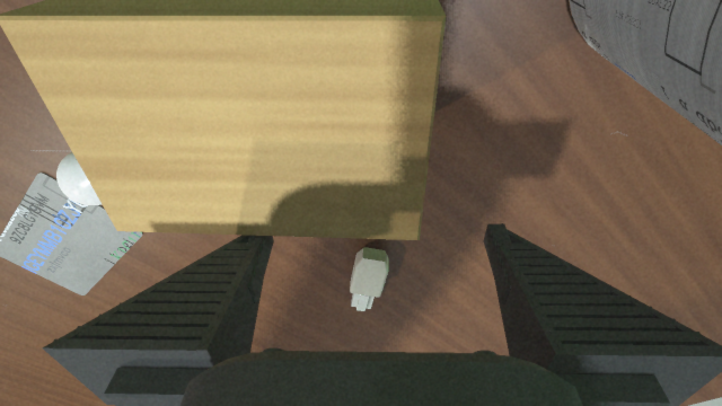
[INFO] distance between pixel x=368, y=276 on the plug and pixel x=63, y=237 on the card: 170 mm
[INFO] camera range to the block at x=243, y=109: 82 mm
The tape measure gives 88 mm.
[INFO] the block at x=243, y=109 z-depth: 88 mm
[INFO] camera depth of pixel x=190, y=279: 98 mm
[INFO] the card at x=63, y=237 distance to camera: 224 mm
